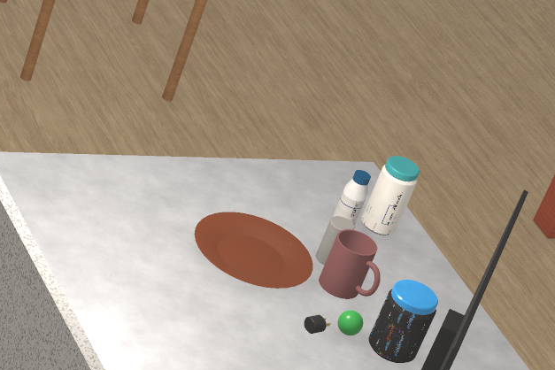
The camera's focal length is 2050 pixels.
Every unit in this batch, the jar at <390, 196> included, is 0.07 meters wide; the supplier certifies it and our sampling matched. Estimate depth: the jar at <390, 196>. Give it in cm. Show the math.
Physical size ≈ 7.0 cm (your figure)
Edge pixels: (374, 188), (407, 203)
Size in the image = √((407 - 374)² + (203 - 188)²) = 36 px
Depth = focal length · physical size / size in the image = 2050 · 7.0 / 36 = 398.6 cm
